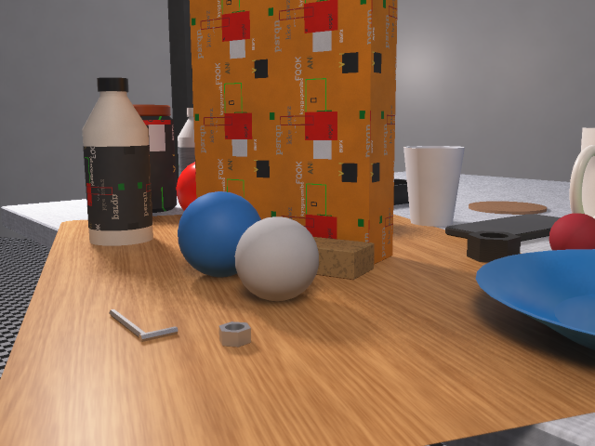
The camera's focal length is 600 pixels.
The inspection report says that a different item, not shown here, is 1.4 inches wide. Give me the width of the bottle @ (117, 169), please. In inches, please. About 2.4 inches across.
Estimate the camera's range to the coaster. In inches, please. The coaster sits about 31.6 inches away.
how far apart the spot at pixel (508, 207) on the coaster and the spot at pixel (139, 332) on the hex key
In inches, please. Roughly 23.8 inches.
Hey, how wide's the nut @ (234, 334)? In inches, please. Looks like 0.7 inches.
